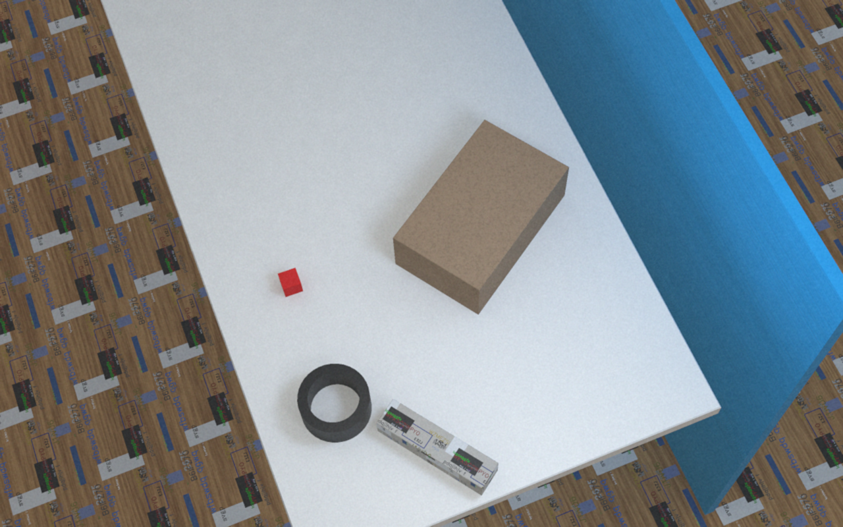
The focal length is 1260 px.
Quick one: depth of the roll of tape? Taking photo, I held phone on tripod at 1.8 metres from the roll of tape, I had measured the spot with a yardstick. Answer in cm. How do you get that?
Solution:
Depth = 180.0 cm (as stated)
Answer: 180.0 cm
